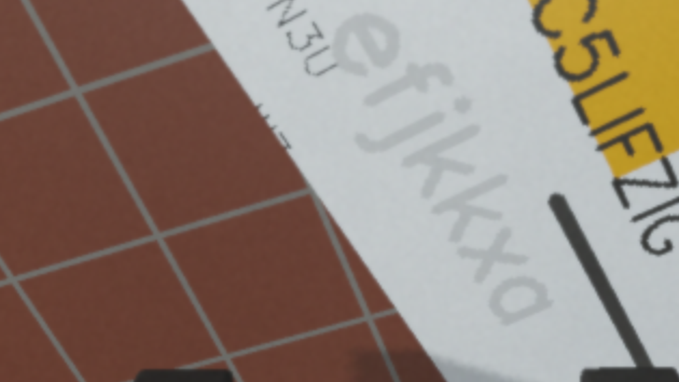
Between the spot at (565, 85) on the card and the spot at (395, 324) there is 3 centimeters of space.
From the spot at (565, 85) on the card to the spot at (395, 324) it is 3 centimeters.
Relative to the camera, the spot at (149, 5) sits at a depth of 7 centimeters.
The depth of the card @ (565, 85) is 7 centimeters.
